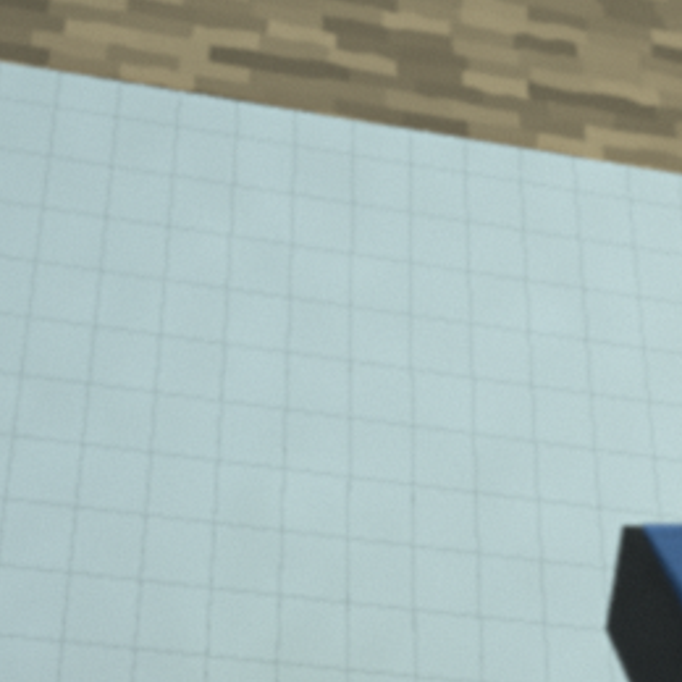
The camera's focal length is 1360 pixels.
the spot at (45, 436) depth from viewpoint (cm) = 40.9
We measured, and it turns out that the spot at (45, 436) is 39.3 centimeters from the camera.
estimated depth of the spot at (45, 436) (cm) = 39.3
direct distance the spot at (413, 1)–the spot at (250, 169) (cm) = 117.7
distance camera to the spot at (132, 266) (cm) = 43
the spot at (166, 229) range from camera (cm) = 44
